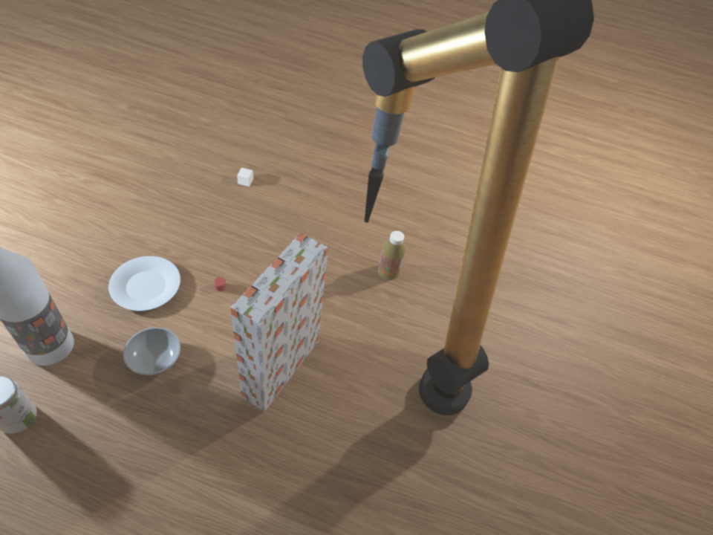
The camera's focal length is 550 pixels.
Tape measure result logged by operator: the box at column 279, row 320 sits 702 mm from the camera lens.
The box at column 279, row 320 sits 702 mm from the camera.
